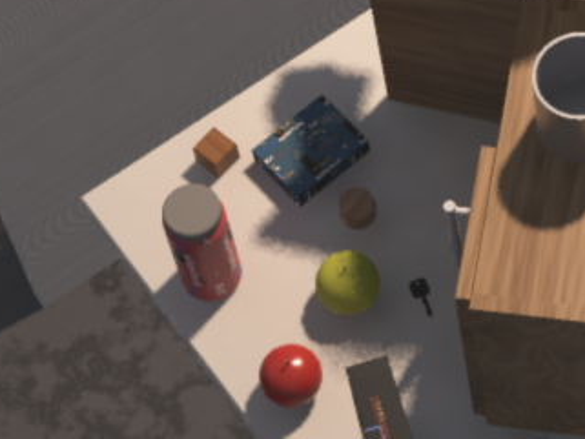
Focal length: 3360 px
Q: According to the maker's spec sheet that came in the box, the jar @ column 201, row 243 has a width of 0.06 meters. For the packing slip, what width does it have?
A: 0.06 meters
